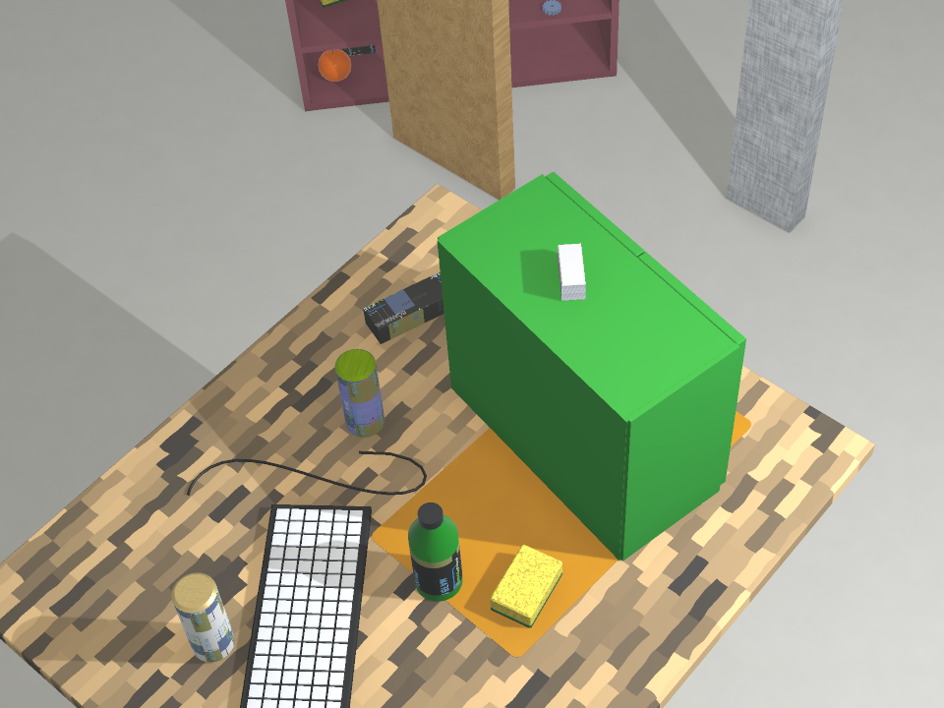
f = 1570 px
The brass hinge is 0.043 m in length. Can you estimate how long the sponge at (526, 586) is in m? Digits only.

0.09

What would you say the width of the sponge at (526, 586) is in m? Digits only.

0.06

